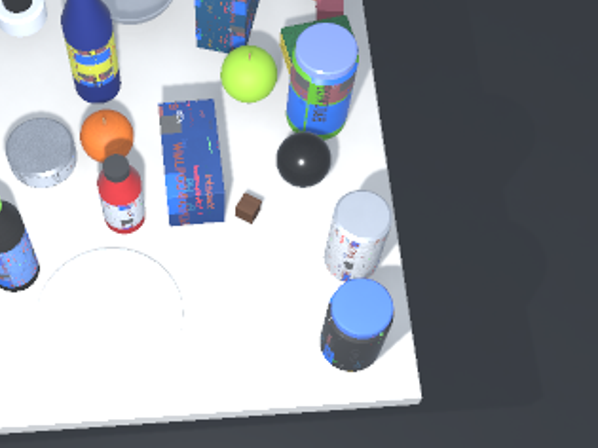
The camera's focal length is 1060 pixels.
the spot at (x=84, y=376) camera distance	1.193 metres
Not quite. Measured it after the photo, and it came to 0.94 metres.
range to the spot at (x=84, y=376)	0.94 metres
